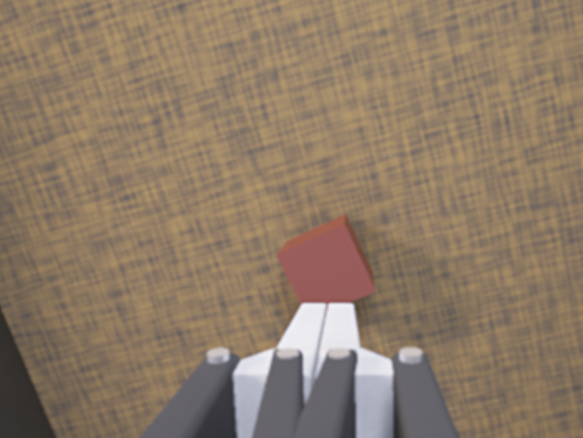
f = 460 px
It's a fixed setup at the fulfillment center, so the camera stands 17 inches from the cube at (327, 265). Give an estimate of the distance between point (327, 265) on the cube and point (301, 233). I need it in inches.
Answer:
3.2 inches
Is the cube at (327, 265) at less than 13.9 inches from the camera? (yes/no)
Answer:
No
